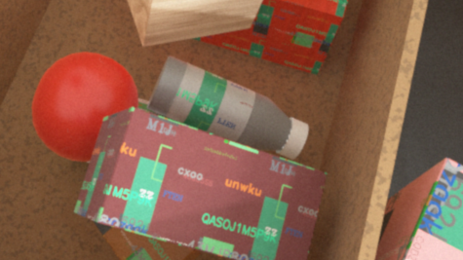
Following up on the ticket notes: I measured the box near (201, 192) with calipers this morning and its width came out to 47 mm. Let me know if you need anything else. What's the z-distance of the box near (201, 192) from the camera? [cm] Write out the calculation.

True span ≈ 4.7 cm (given)
Edges: (187, 246), (218, 136)
Span in the image = √((218 − 187)² + (246 − 136)²) = 114 px
Focal length ≈ 610 px
Distance from the camera = focal length × true span / span in the image = 610 × 4.7 / 114 = 25.1 cm
